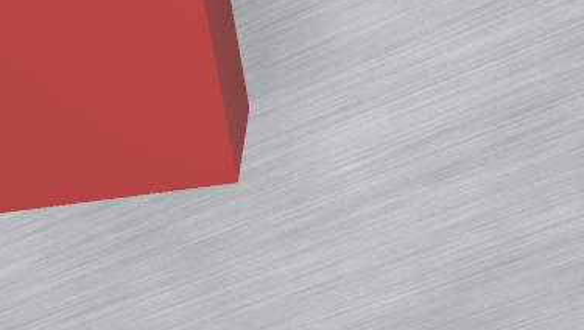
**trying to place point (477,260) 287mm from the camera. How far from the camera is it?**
222mm

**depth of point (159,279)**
225mm

